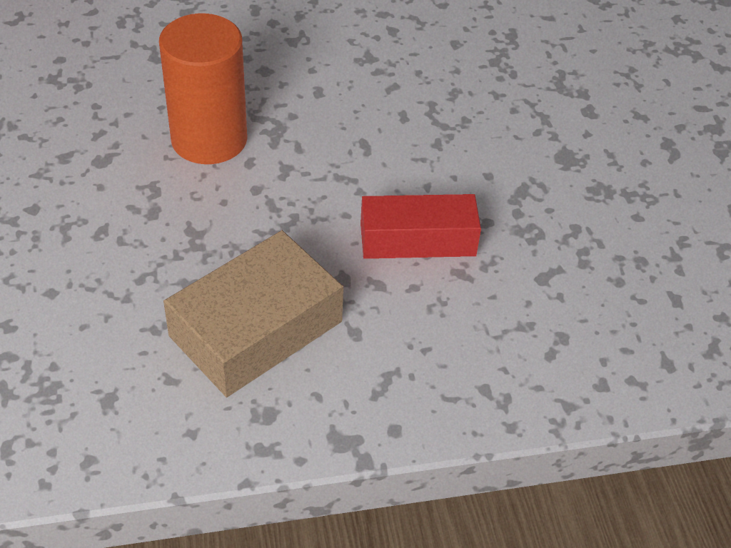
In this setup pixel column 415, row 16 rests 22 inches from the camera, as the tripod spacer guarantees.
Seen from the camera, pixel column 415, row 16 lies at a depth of 22 inches.
